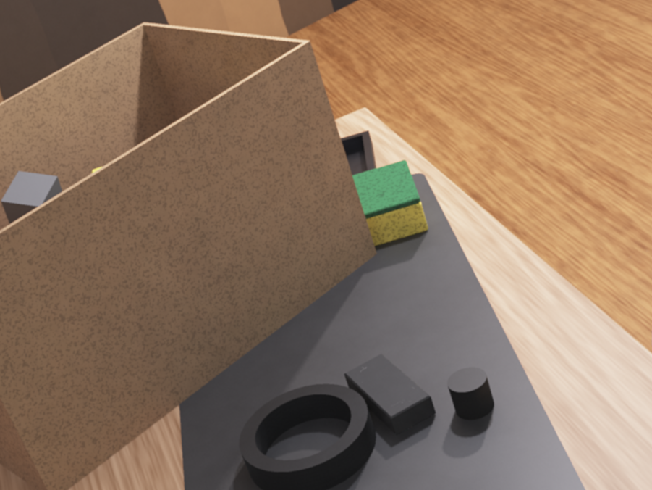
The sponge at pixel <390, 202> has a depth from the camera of 1.189 metres.
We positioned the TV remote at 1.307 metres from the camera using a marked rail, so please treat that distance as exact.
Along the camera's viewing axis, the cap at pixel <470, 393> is 0.927 metres out.
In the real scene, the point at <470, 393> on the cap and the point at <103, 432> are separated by 0.305 metres, point to point.
